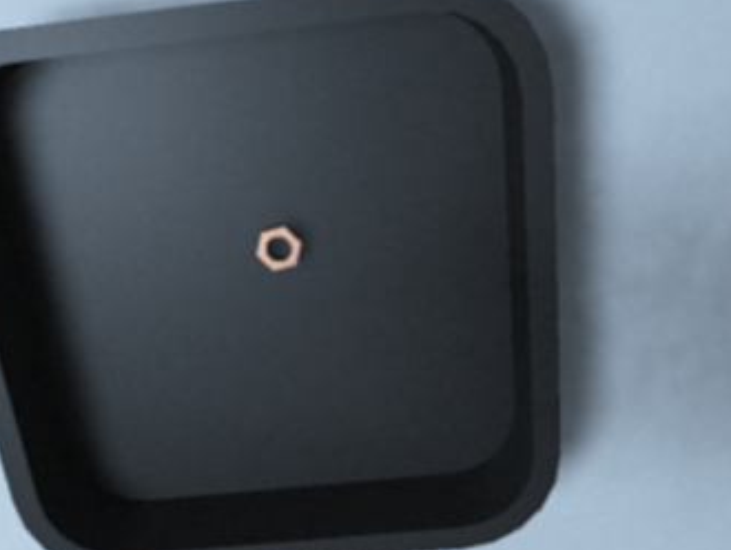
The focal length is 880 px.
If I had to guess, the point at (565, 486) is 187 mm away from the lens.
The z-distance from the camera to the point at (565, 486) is 245 mm.
